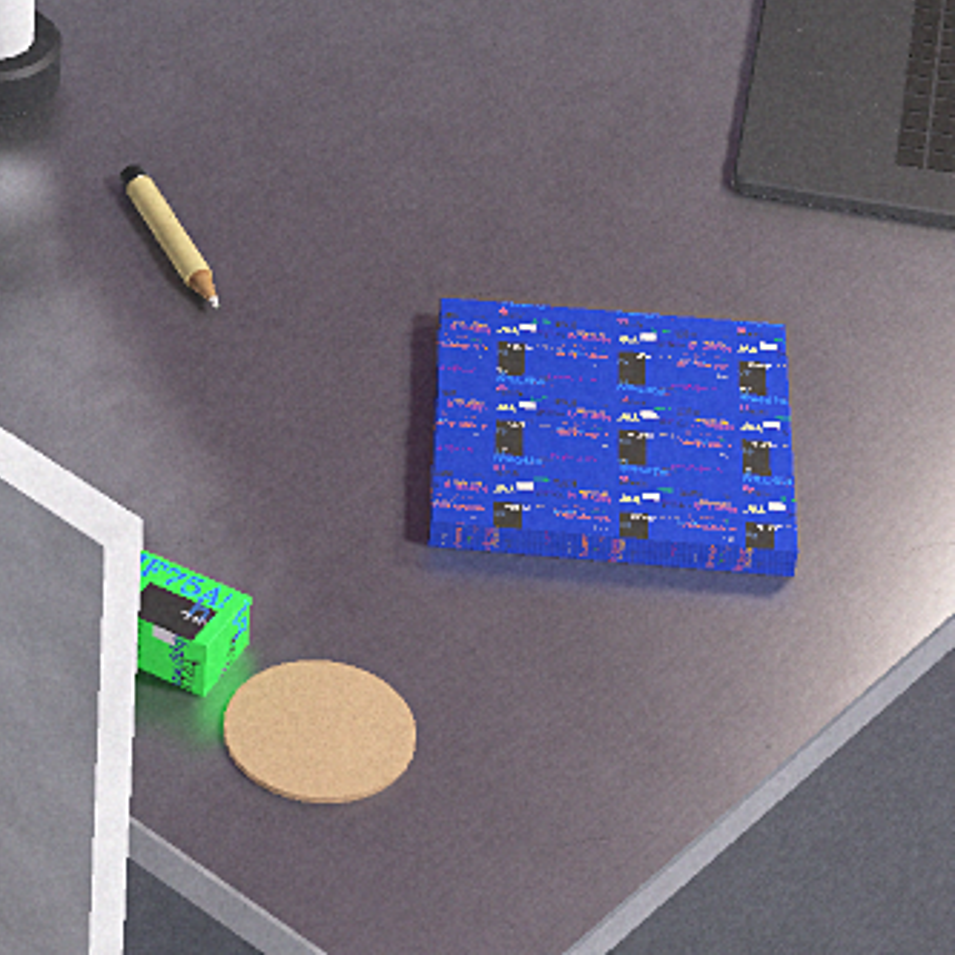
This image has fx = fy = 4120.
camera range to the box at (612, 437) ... 2.3 m
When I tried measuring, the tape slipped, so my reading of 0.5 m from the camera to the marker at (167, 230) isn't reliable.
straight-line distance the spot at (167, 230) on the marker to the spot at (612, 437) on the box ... 0.3 m
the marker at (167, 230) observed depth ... 2.5 m
